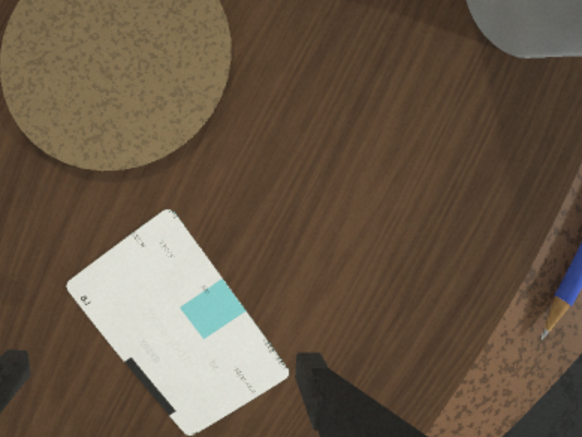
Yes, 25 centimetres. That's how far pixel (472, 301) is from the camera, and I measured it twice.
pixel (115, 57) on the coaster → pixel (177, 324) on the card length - 13 centimetres
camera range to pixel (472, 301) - 25 centimetres
